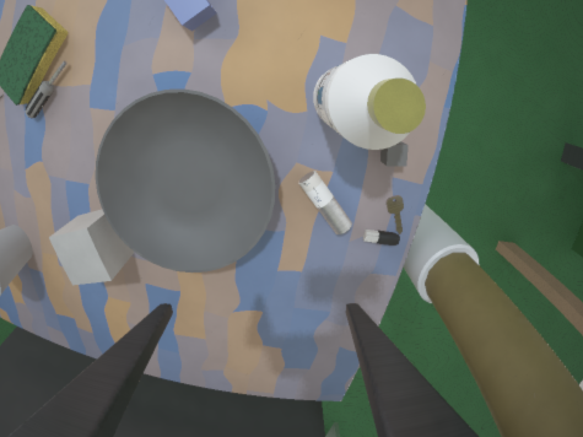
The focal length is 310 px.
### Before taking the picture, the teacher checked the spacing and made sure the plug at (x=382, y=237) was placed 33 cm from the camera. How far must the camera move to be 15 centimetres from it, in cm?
That comes to 18 centimetres.

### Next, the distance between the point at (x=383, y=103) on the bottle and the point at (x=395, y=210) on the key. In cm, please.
Straight line: 20.2 centimetres.

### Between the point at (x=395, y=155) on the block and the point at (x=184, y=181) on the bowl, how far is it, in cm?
It comes to 21.7 centimetres.

